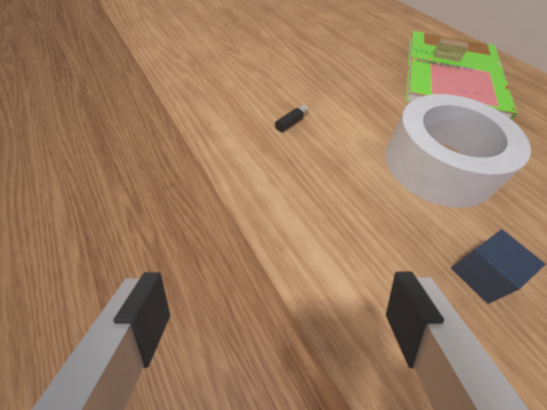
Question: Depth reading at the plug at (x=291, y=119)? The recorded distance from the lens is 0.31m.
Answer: 0.31m

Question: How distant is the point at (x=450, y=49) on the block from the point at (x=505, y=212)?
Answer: 0.25m

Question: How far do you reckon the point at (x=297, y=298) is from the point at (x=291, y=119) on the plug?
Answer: 0.19m

